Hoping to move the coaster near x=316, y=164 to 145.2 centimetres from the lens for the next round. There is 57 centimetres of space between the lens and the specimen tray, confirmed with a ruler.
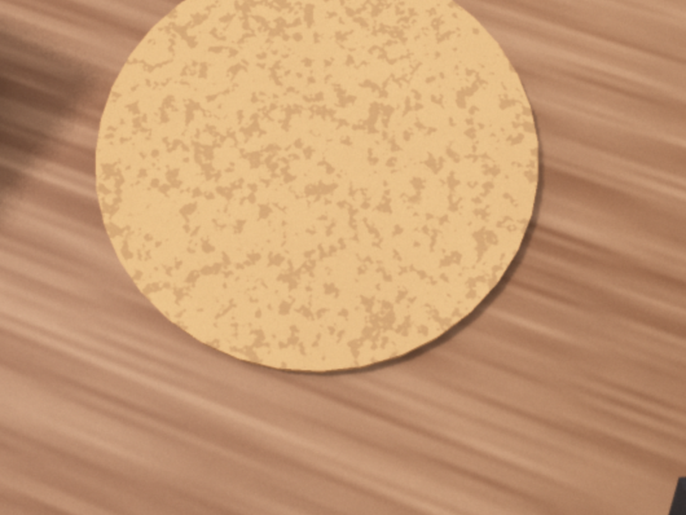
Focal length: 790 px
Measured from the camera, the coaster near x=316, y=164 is 17.3 centimetres away.
